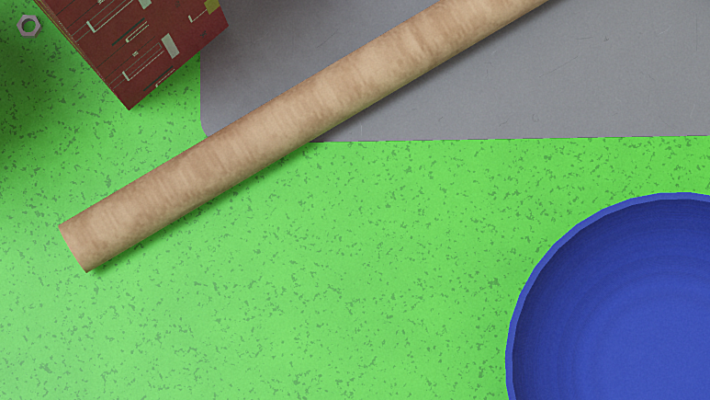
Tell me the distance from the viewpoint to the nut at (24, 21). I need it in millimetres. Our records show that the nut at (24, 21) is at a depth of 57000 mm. About 979 mm, going by the photo. Is 57000 mm a typo?
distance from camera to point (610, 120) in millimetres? 964 mm
